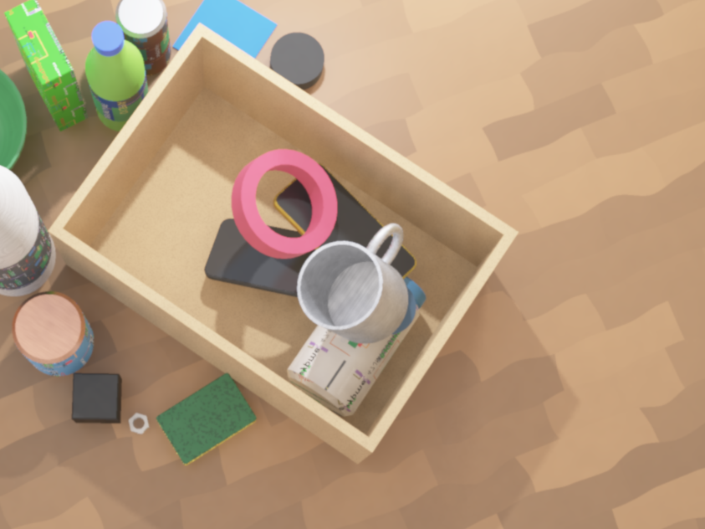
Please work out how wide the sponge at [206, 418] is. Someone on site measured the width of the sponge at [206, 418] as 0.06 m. 0.06 m wide.
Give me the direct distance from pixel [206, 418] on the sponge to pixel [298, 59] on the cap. I get 0.42 m.
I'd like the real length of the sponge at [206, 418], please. It's 0.09 m long.
